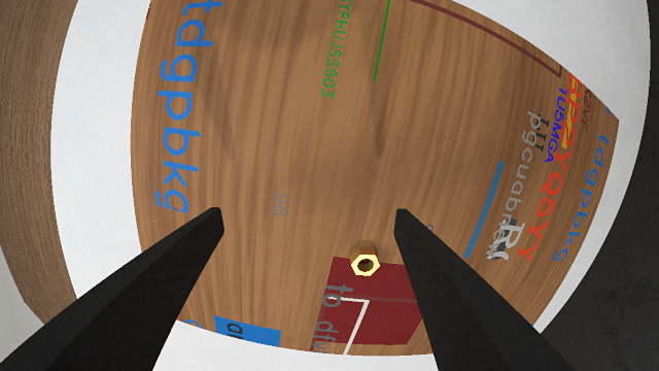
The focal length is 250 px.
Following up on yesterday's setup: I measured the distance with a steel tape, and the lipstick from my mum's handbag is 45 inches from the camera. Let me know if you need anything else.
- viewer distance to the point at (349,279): 6.3 inches
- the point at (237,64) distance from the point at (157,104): 2.3 inches
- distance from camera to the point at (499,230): 6 inches
